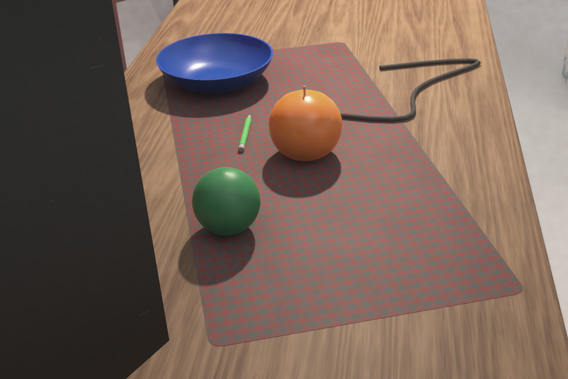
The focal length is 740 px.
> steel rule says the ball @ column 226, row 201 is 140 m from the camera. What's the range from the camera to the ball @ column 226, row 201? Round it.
About 0.69 m, going by the photo. Is 140 m a typo?
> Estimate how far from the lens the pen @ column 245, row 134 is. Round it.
0.89 m
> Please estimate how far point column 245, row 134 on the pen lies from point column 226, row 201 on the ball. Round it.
0.21 m
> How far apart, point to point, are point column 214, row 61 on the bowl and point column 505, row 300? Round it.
0.59 m
